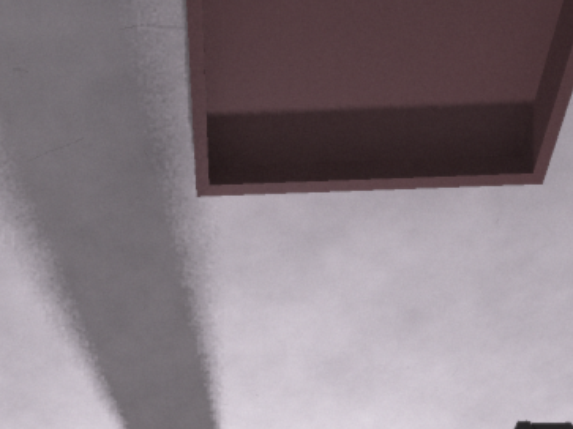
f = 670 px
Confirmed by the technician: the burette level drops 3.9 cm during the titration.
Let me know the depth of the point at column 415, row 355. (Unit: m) 0.465
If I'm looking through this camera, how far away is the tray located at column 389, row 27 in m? 0.329
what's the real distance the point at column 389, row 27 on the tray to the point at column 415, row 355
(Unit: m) 0.233
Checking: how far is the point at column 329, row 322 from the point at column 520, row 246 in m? 0.123
